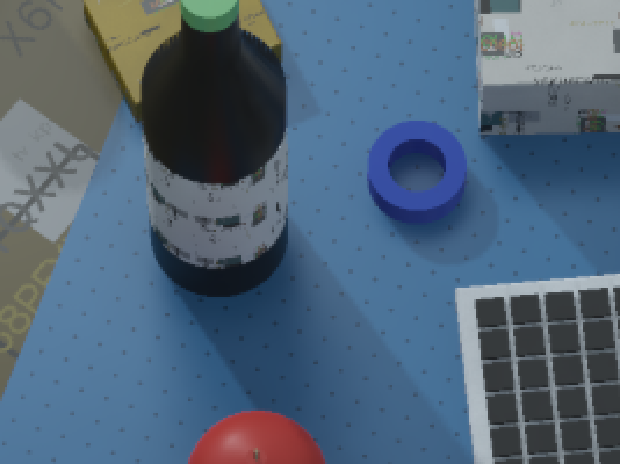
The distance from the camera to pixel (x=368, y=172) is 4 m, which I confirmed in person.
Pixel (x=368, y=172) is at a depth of 4 m.
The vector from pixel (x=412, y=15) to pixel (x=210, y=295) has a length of 0.27 m.
